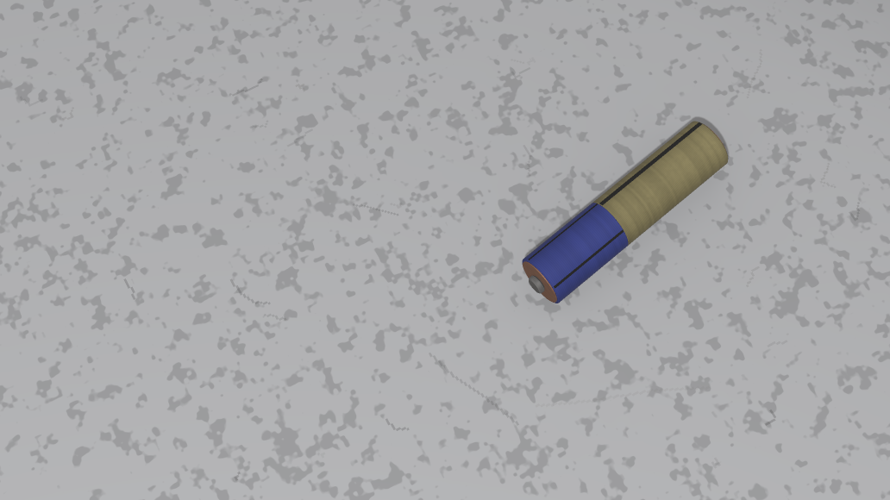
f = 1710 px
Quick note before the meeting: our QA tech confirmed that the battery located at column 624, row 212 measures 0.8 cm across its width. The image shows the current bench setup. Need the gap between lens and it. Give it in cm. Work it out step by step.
True span ≈ 0.8 cm, as given
Edge pixels: (607, 190), (642, 233)
Span in pixels = √((642 - 607)² + (233 - 190)²) = 55 px
Depth = focal length · true span / span in pixels = 1710 · 0.8 / 55 = 24.9 cm
